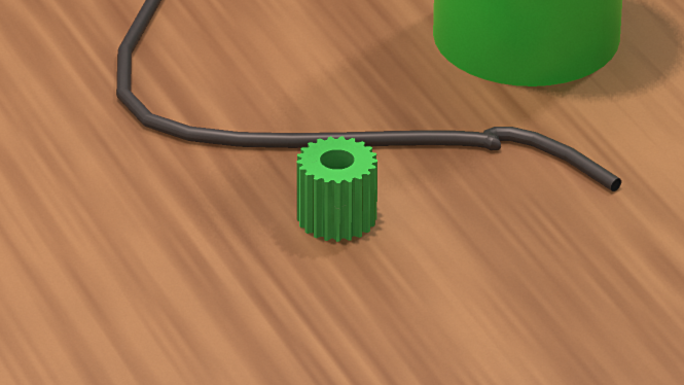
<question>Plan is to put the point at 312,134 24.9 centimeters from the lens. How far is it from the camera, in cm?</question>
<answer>Roughly 101.3 centimeters</answer>
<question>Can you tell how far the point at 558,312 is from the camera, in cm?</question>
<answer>Roughly 94.9 centimeters</answer>
